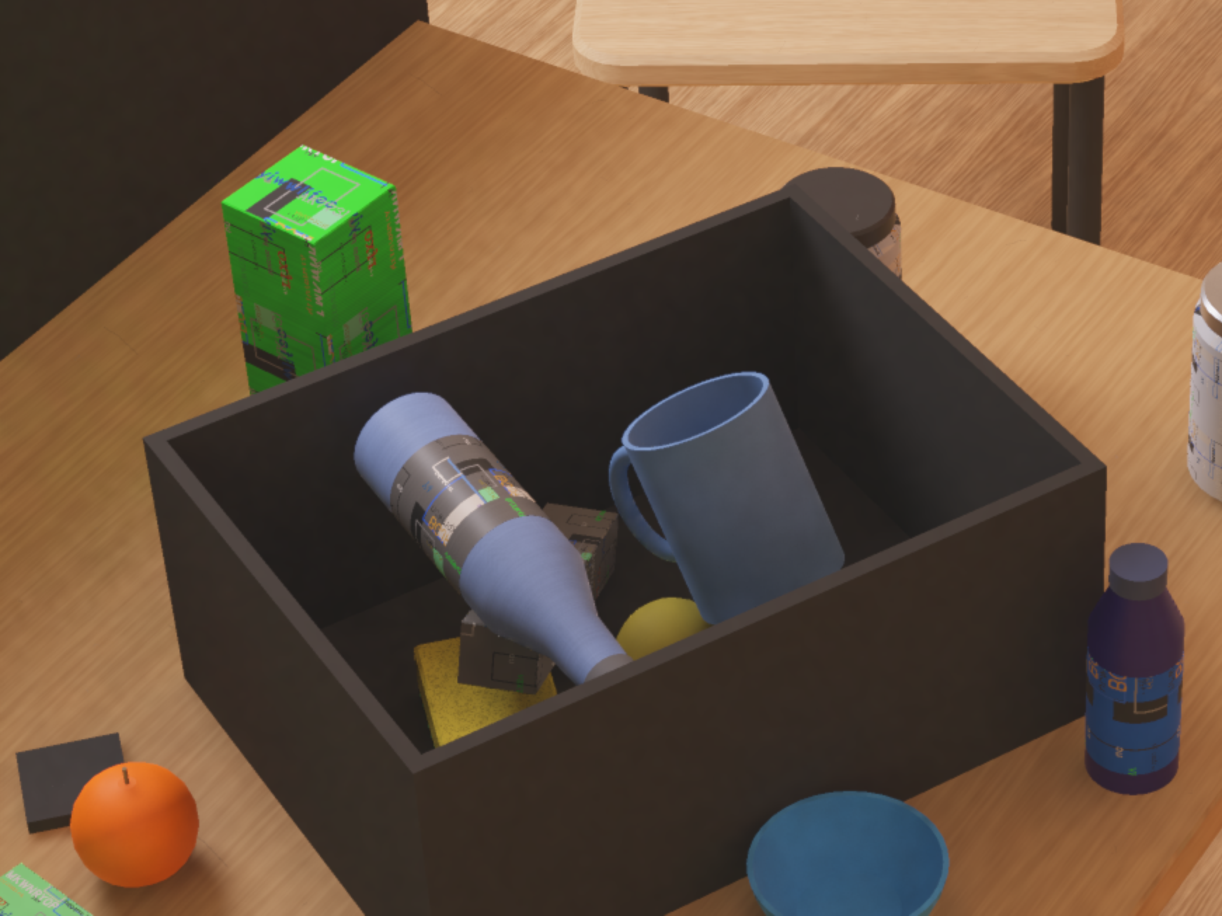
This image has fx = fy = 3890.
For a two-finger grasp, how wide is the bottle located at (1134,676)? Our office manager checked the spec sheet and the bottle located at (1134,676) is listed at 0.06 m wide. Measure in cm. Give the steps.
True size ≈ 6.0 cm, as given
So the width is 6.0 cm.
